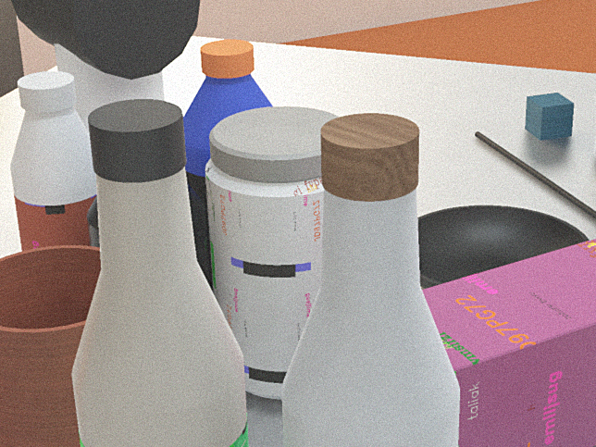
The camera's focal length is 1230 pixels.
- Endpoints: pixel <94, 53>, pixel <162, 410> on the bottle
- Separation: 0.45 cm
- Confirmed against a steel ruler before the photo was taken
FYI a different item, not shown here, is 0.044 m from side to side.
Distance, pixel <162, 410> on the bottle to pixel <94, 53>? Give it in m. It looks closer to 0.45 m, so I'd double-check that 0.45 cm.
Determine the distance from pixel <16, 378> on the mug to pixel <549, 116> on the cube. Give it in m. 0.566 m
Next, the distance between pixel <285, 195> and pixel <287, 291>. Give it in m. 0.053 m
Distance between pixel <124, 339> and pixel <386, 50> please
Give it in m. 3.72 m
